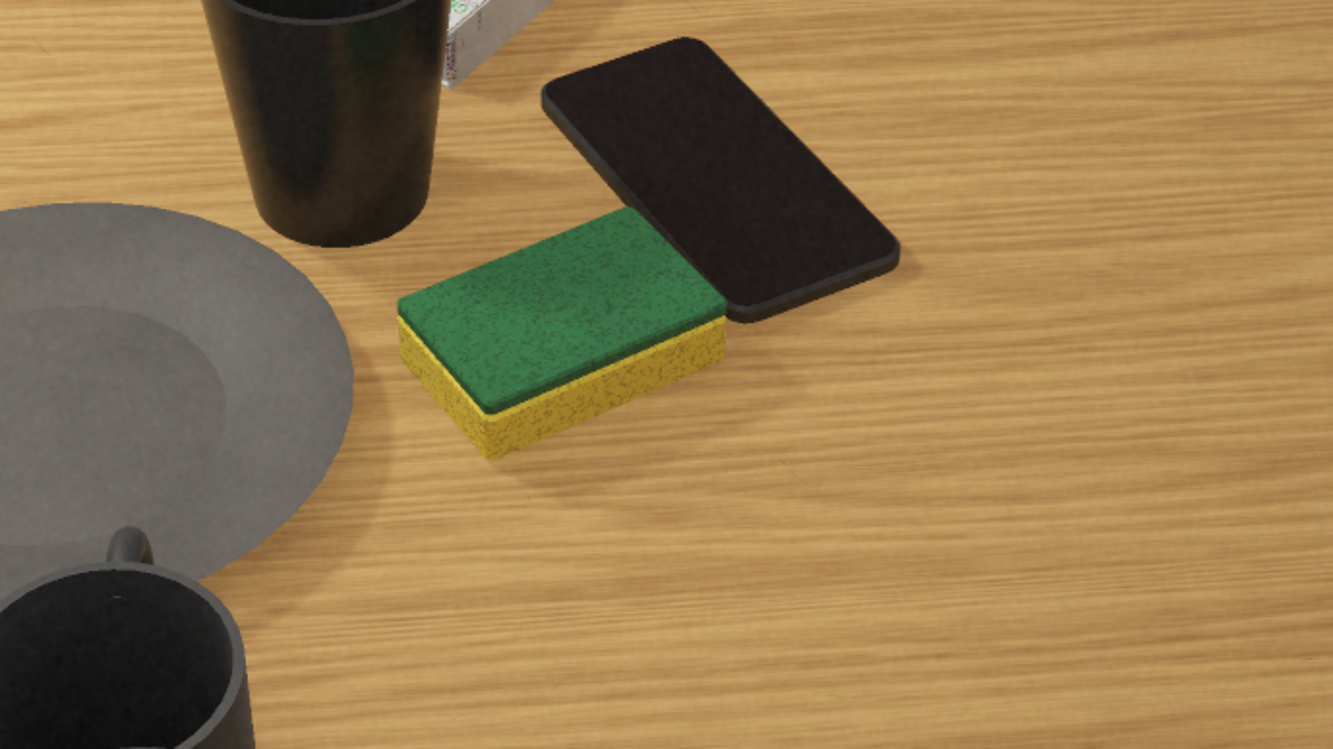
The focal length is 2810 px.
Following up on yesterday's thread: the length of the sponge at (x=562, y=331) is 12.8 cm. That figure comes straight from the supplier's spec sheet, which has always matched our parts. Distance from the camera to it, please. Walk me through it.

Physical size = 12.8 cm (from the question)
Endpoints: (427, 388), (696, 270)
Apparent size = sqrt((696 - 427)^2 + (388 - 270)^2) = 294 px
Depth = focal length * physical size / apparent size = 2810 * 12.8 / 294 = 122.3 cm
